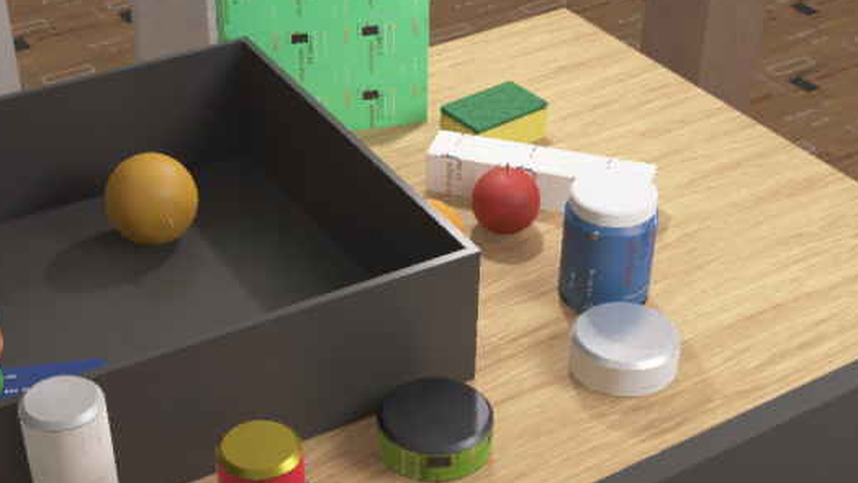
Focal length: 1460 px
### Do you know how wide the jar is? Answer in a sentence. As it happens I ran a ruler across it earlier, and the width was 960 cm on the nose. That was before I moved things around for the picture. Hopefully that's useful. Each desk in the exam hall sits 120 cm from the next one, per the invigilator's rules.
960 cm can't be right. It looks like about 7.2 cm.

